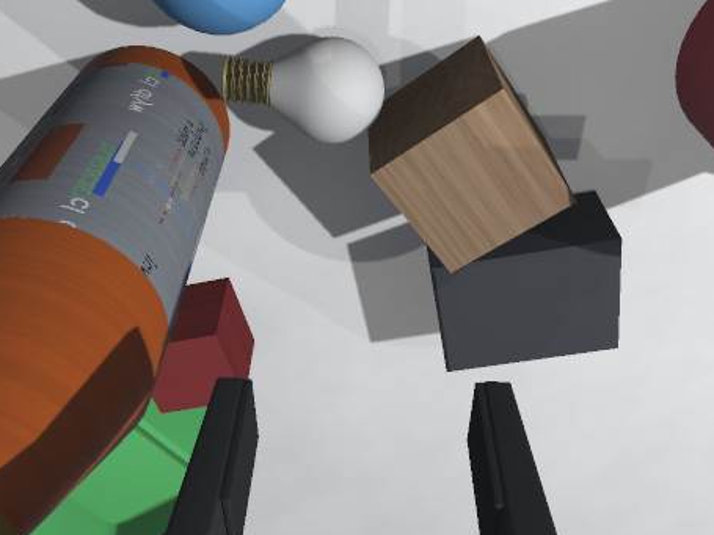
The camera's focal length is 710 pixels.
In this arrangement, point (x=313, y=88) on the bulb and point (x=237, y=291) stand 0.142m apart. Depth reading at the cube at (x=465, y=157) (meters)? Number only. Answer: 0.268
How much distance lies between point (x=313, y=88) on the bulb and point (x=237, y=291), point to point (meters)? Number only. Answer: 0.142
